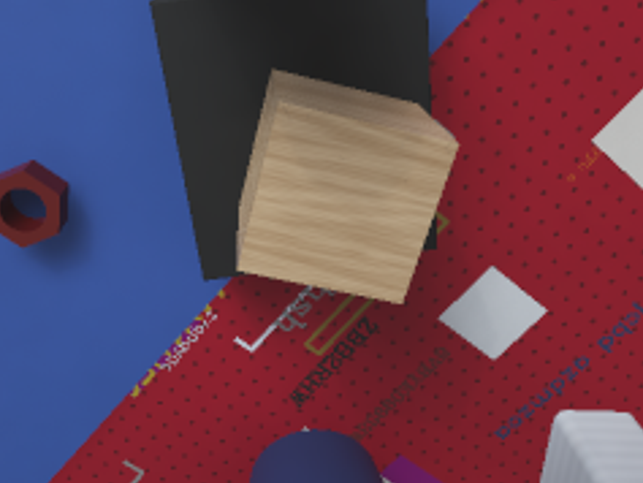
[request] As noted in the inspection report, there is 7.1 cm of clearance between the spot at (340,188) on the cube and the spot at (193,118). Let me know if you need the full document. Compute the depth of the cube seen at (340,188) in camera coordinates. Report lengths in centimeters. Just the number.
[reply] 20.3
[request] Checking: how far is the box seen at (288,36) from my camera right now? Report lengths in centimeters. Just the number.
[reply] 23.6
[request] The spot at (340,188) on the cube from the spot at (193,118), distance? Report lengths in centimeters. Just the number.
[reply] 7.1
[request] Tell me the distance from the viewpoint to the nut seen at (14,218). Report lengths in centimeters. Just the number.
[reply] 28.3
